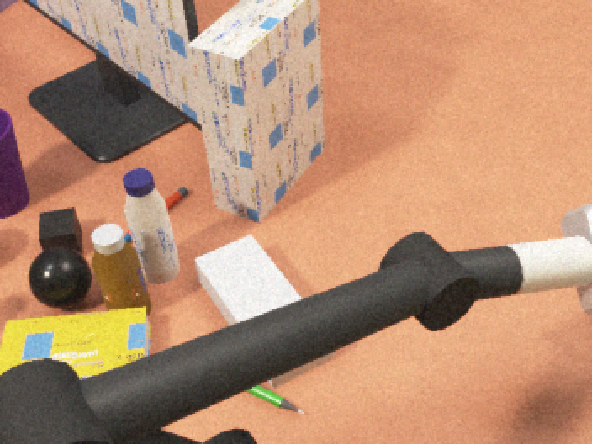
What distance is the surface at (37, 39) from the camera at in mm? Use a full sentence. The camera is separated from the surface at (37, 39) by 1300 millimeters.
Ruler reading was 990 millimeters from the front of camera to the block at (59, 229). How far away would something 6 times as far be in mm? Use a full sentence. Going by the figure you gave, it's 5940 millimeters.
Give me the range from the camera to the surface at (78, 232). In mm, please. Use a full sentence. The camera sees the surface at (78, 232) at a depth of 1012 millimeters.
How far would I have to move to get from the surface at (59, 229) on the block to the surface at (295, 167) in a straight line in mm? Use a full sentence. Measured point to point, the surface at (59, 229) on the block and the surface at (295, 167) are 309 millimeters apart.
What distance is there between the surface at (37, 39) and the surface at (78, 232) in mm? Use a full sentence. A string stretched from the surface at (37, 39) to the surface at (78, 232) would measure 534 millimeters.
